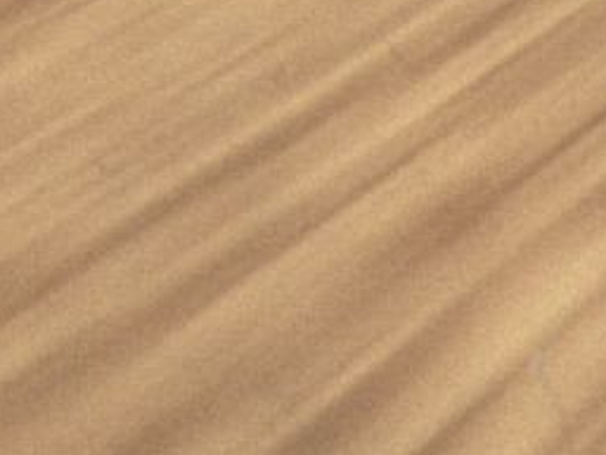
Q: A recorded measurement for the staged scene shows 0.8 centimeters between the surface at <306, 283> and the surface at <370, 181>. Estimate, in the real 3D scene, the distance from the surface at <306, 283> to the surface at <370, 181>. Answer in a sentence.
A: That's given as 0.8 centimeters.
